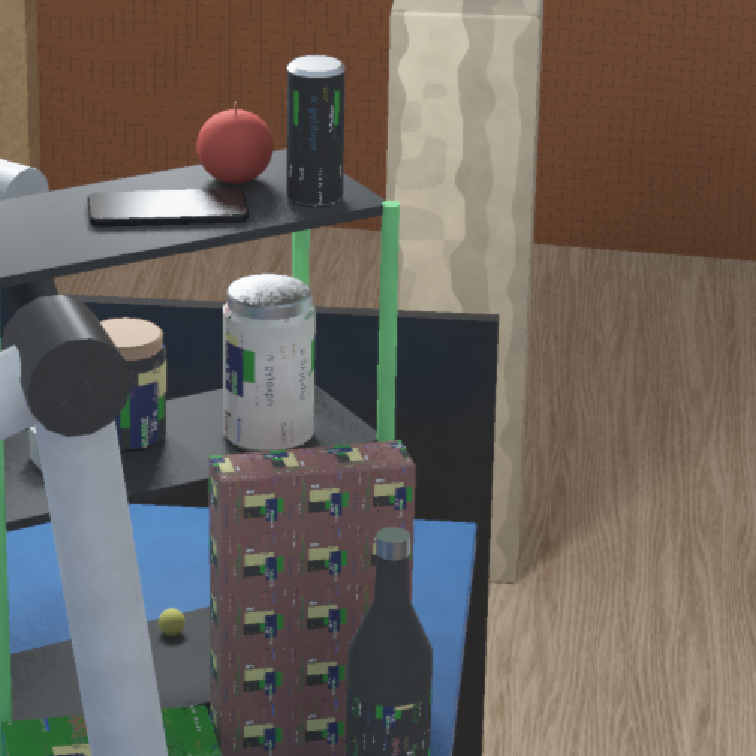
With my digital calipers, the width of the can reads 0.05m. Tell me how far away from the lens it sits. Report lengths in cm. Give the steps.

Real span = 5.0 cm (as stated)
Endpoints: (288, 131), (344, 132)
Span in the image = sqrt((344 - 288)**2 + (132 - 131)**2) = 56 px
Focal length ~ 3260 px
Depth = focal length * real span / span in the image = 3260 * 5.0 / 56 = 291.1 cm
